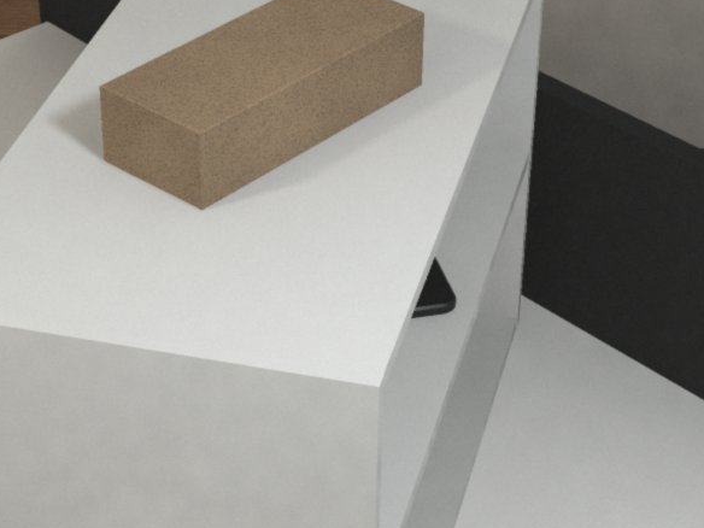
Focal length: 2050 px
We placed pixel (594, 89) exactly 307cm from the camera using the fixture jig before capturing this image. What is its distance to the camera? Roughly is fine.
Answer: It's 307cm, as stated.
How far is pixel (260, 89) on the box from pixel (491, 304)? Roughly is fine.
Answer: I get 43cm.
